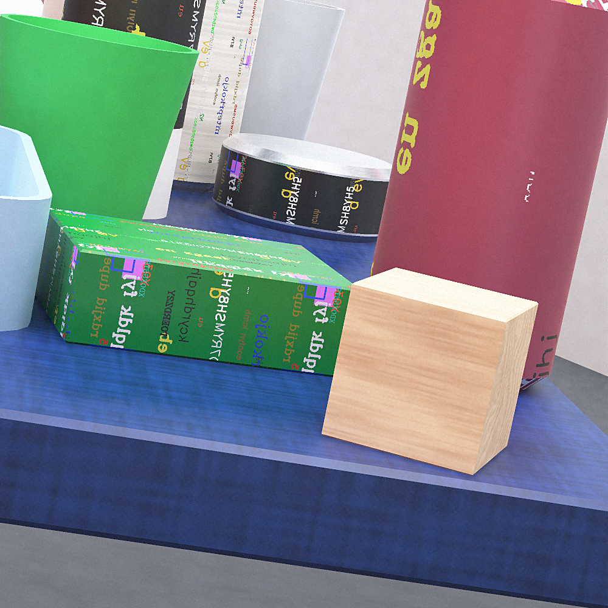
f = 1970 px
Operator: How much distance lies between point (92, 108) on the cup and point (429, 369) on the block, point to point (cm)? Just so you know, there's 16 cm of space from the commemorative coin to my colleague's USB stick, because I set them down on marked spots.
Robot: 26.4 cm
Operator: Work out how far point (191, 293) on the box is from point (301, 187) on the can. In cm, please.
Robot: 29.8 cm
